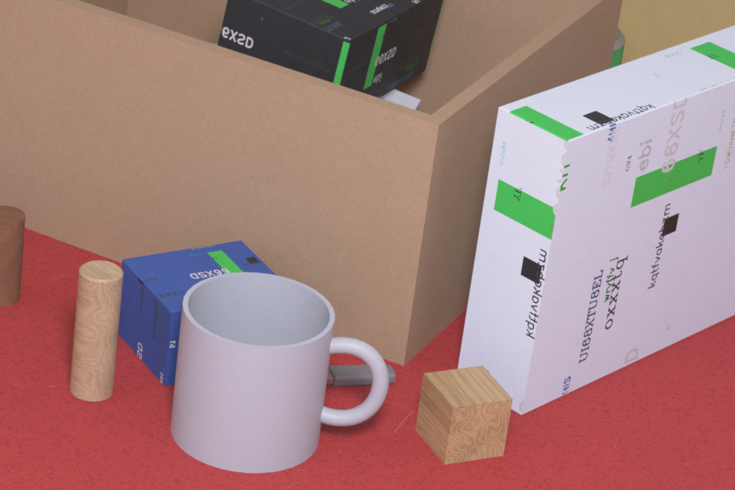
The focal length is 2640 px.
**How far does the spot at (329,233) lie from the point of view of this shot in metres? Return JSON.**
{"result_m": 1.67}

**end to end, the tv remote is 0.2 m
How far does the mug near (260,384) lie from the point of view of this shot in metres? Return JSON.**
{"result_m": 1.52}

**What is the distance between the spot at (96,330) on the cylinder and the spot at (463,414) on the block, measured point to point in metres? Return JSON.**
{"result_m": 0.22}

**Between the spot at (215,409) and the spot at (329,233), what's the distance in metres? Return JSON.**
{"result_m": 0.18}

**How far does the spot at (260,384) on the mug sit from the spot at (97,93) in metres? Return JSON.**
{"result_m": 0.28}

